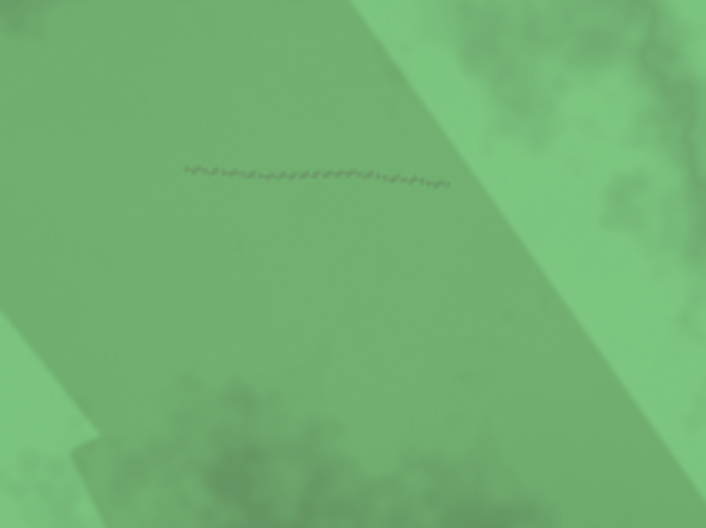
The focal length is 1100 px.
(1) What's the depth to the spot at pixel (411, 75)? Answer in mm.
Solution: 151 millimeters
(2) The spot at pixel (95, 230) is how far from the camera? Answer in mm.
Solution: 153 millimeters
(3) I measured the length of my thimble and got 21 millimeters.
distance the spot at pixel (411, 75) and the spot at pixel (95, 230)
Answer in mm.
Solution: 48 millimeters
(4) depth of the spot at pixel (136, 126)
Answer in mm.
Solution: 152 millimeters
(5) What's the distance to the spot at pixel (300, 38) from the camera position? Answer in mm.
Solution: 151 millimeters
